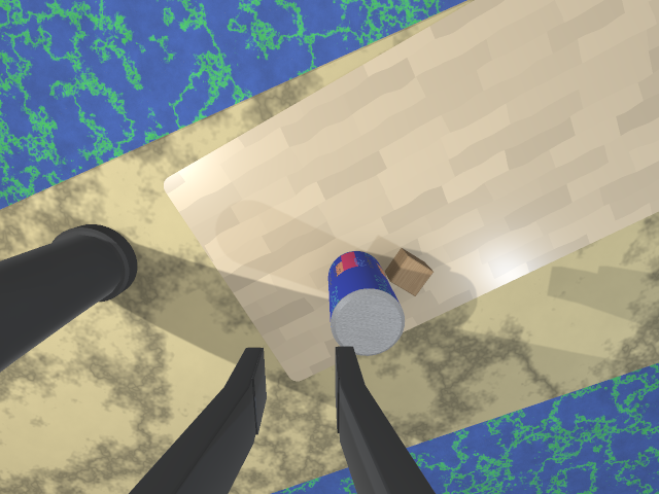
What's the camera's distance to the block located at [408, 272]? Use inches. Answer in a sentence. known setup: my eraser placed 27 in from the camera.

That's 14.7 in.

